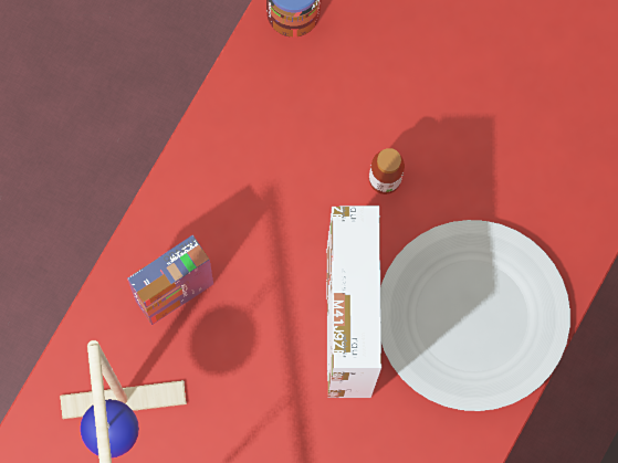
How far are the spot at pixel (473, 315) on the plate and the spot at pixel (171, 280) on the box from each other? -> about 0.42 m
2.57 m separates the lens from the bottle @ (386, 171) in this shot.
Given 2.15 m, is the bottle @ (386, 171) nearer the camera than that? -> no
